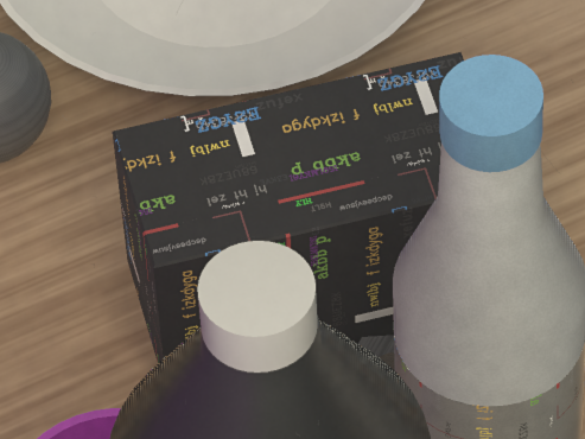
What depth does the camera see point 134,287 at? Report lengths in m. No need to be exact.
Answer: about 1.4 metres
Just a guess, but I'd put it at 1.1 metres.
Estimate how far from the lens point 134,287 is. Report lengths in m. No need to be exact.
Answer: about 1.4 metres
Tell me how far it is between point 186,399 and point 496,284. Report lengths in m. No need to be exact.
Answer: about 0.18 metres
